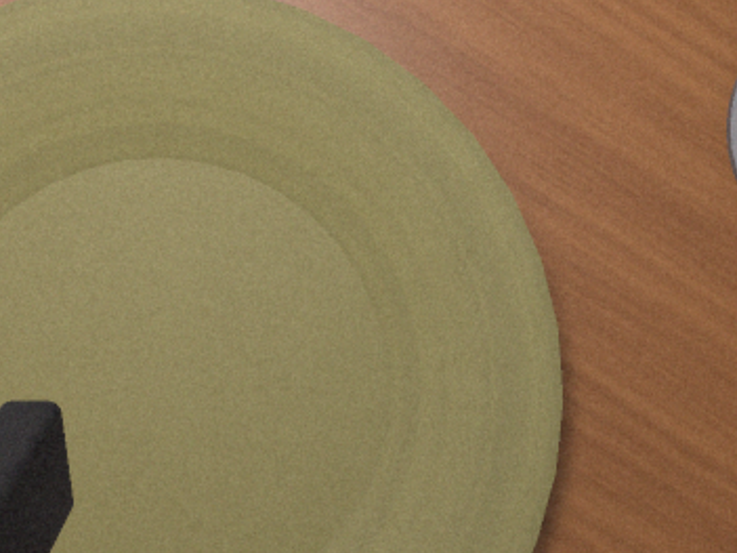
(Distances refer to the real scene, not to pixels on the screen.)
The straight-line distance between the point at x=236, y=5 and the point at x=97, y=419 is 0.131 meters.
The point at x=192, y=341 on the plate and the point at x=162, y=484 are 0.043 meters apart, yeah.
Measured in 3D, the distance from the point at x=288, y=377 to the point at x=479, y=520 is 0.071 meters.
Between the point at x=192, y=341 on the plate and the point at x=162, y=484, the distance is 0.043 meters.
